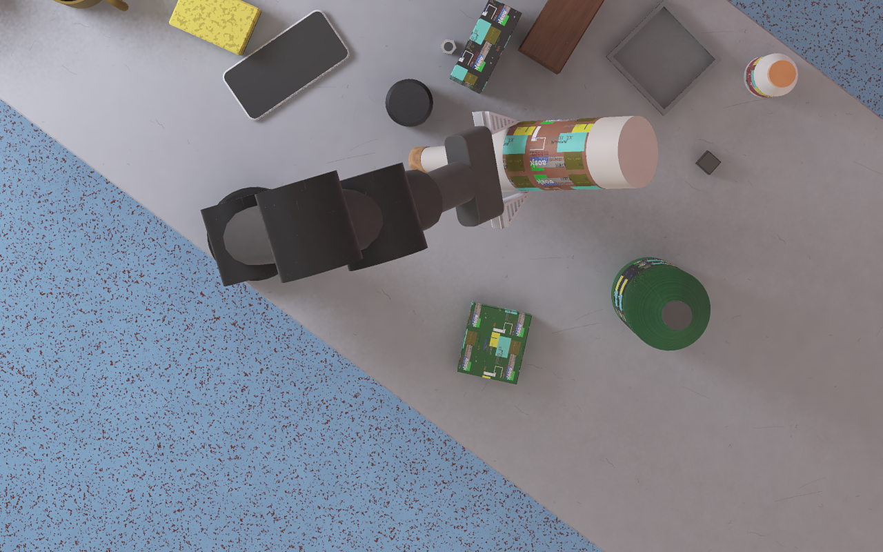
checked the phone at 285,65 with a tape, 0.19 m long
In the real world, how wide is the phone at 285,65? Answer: 0.09 m
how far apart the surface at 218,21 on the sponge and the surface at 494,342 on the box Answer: 0.66 m
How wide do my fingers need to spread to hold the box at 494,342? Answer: 0.1 m
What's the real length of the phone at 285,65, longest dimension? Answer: 0.19 m
